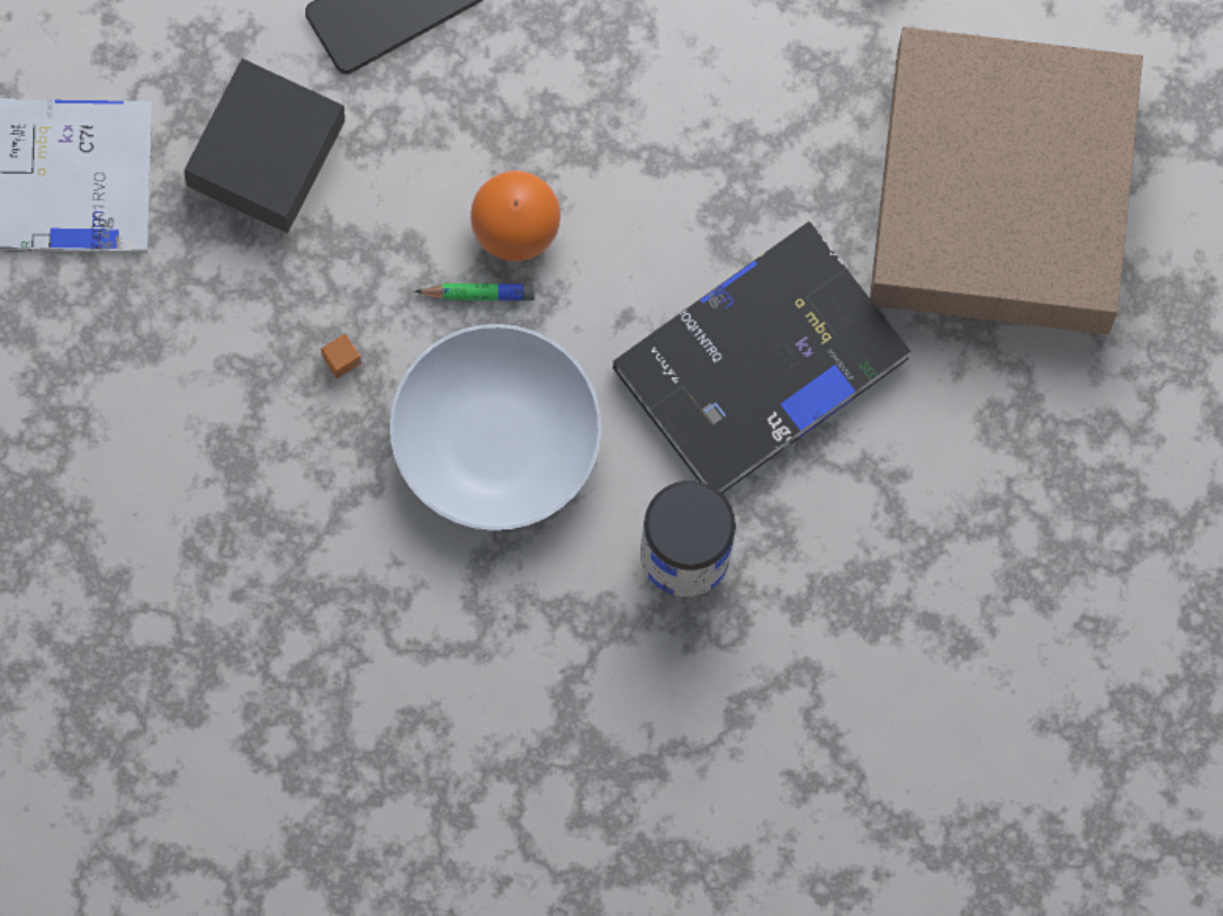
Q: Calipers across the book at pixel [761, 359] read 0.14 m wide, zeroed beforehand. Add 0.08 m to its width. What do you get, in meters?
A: 0.22 m
